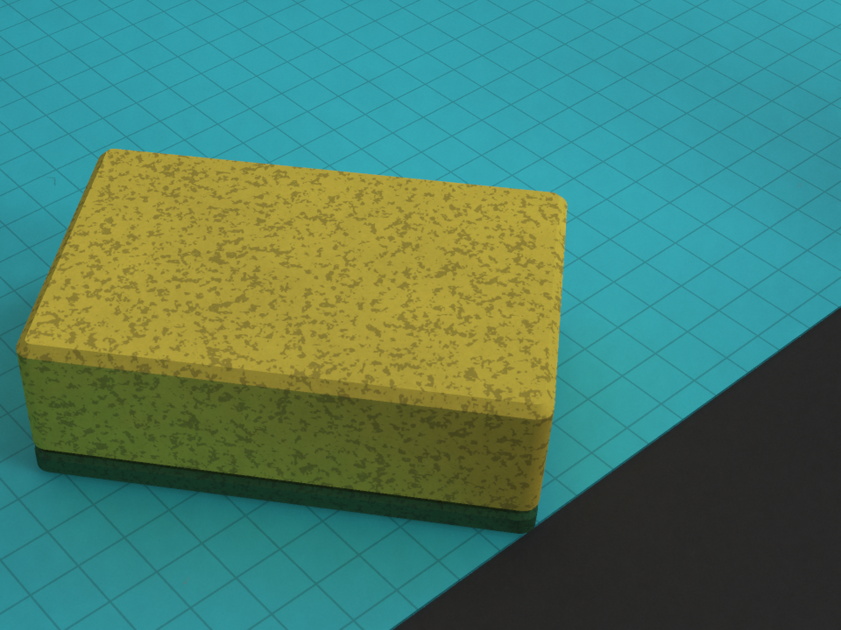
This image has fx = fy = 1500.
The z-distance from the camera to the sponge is 0.287 meters.
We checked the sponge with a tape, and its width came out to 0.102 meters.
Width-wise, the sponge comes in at 0.102 meters.
